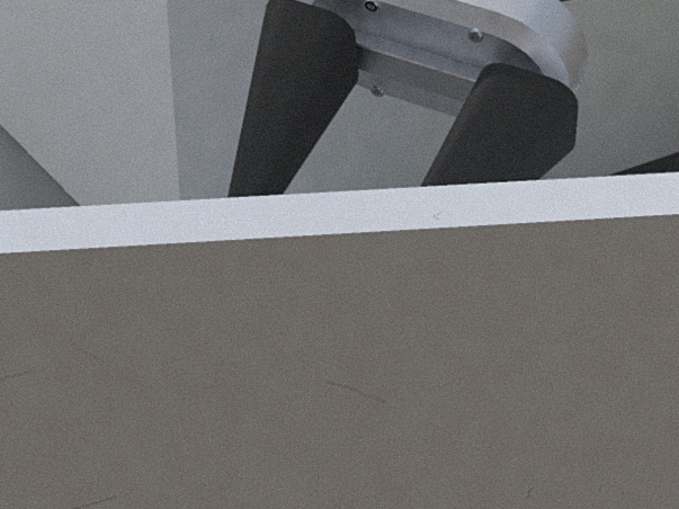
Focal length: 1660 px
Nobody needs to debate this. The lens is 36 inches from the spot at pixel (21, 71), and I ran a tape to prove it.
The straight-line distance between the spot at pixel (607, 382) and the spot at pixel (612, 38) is 19 inches.
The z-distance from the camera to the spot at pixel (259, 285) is 15 inches.
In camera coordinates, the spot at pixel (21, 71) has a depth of 36 inches.
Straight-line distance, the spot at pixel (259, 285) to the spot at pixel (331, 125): 16 inches.
